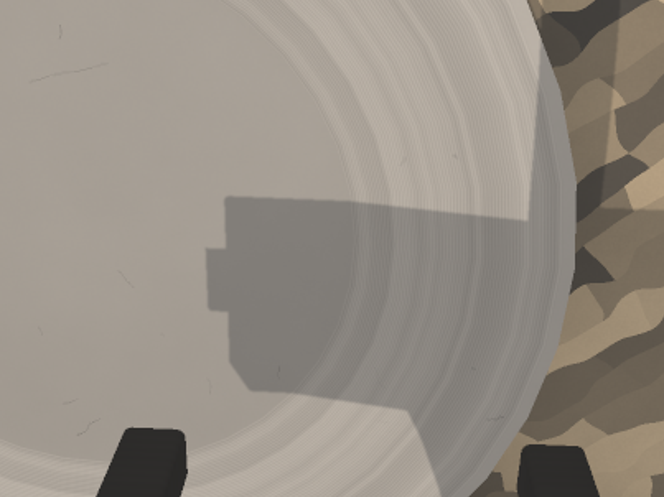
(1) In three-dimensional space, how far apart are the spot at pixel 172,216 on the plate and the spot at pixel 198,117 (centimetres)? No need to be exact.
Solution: Approximately 3 cm
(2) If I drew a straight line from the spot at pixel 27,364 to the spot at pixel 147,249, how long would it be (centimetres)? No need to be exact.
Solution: Approximately 5 cm
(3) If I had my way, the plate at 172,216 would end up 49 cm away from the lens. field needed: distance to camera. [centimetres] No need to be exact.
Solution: Approximately 23 cm
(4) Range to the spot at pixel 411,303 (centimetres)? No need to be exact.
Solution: Approximately 23 cm
